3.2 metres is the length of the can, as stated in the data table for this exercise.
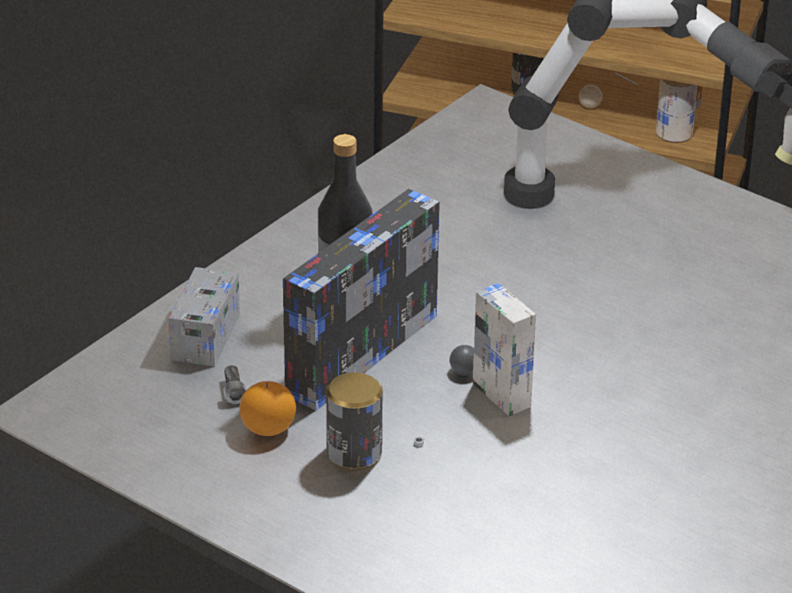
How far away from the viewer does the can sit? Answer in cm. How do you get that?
3.2 metres can't be right, so I'll go by the picture.
True span ≈ 12.7 cm
Opposite edges: (354, 372), (354, 468)
Span in the image = 468 - 372 = 96 px
Focal length ≈ 2440 px
Distance from the camera = focal length · true span / span in the image = 2440 · 12.7 / 96 = 322.8 cm
